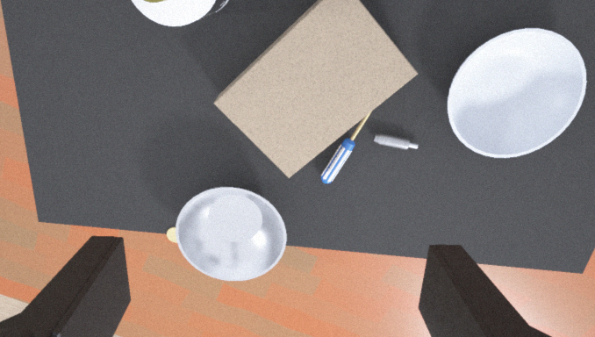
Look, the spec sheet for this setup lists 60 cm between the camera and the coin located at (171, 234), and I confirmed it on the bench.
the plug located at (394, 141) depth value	53 cm
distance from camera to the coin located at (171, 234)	60 cm
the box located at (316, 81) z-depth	47 cm
